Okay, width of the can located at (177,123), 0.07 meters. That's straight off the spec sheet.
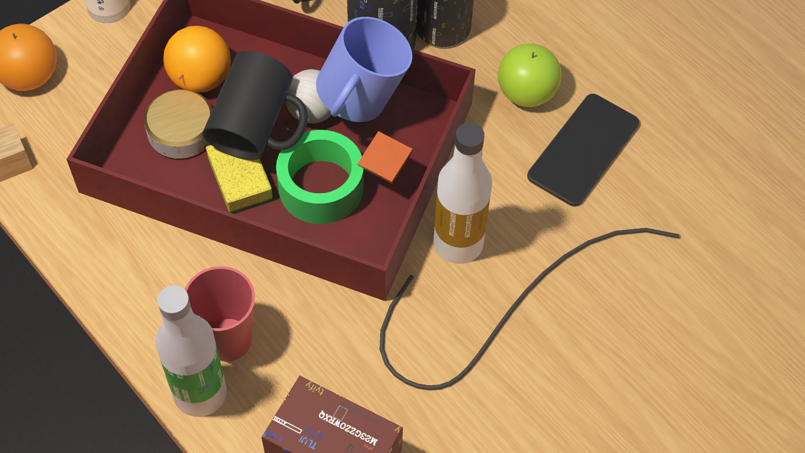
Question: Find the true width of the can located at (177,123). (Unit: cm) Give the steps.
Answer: Real size ~ 7.0 cm (from the question)
Answer: 7.0 cm
